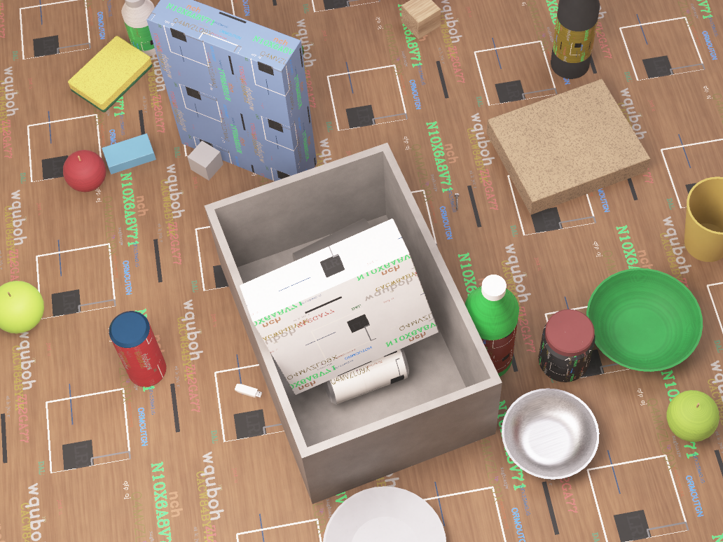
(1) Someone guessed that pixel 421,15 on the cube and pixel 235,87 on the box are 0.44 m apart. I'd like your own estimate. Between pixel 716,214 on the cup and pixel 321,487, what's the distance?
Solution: 0.69 m
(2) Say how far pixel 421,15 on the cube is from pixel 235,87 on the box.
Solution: 0.4 m
